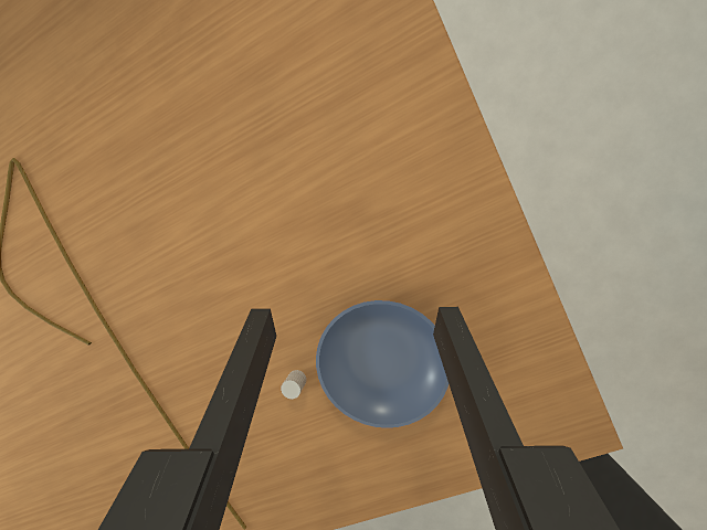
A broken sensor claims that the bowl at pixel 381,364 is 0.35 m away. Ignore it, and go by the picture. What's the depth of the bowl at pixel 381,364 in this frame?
About 0.253 m
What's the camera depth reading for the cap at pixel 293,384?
About 0.251 m
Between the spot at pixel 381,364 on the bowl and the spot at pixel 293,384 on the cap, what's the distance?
About 0.082 m
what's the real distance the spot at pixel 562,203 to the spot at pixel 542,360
About 0.934 m
